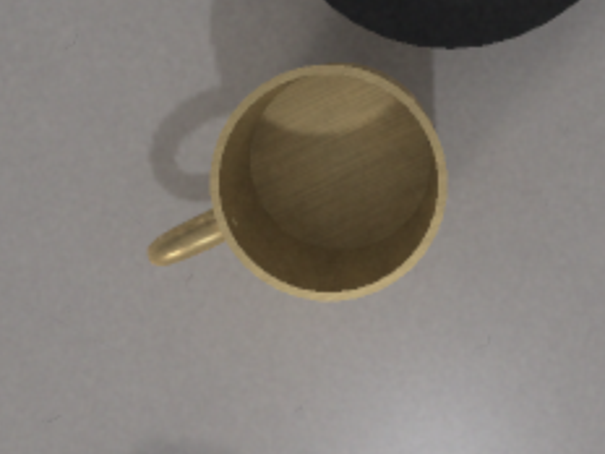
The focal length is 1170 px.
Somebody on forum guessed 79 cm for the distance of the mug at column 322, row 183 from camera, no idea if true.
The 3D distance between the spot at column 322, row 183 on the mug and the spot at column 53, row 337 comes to 13 cm.
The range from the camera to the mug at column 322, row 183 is 48 cm.
